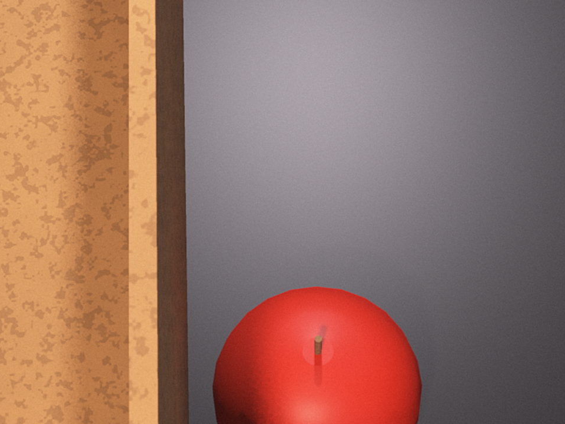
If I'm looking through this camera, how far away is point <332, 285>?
84.4 cm.
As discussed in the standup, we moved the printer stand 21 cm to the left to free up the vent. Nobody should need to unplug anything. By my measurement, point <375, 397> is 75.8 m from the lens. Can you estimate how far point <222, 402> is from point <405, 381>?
6.2 cm.
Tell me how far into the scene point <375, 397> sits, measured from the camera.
Roughly 75.8 cm. The 75.8 m figure must have the wrong number or unit.
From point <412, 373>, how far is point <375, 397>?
2.2 cm.
